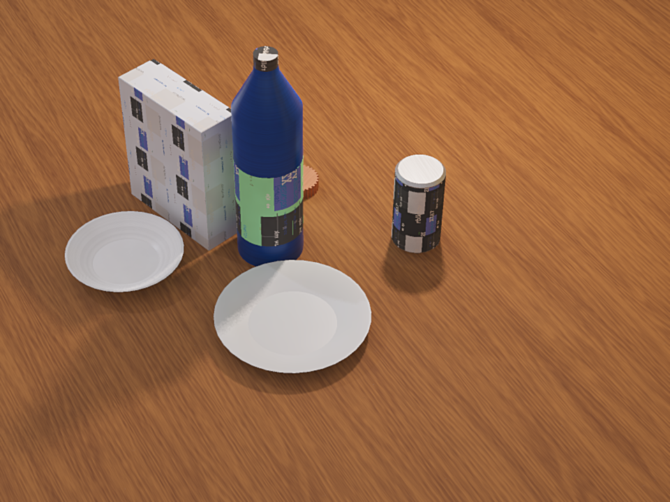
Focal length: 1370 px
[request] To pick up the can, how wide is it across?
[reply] 6 centimeters
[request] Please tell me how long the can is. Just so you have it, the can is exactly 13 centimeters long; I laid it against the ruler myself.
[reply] 13 centimeters
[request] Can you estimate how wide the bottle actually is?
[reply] 8 centimeters
